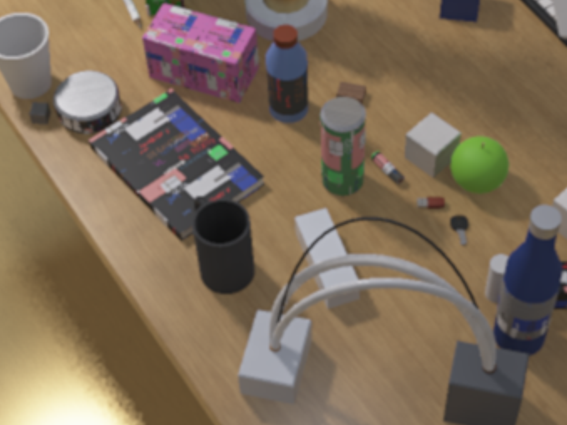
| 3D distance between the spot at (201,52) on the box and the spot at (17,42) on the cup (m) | 0.26 |
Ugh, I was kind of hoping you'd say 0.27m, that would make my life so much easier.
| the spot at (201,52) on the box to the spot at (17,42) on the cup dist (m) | 0.26 |
